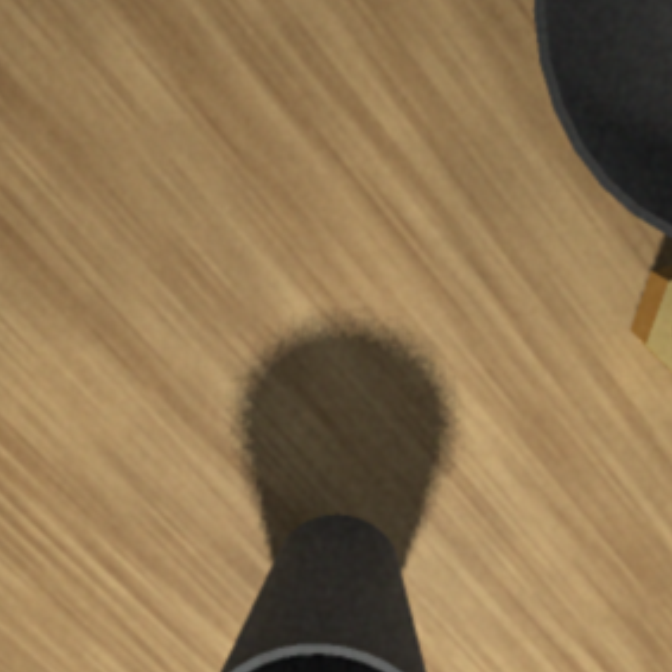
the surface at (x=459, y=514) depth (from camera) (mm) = 328
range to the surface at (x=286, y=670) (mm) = 304
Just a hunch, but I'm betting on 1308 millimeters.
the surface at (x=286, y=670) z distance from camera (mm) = 304
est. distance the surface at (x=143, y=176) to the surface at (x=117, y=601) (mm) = 172
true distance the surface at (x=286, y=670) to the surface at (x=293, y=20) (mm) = 227
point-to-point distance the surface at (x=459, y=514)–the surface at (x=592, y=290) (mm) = 99
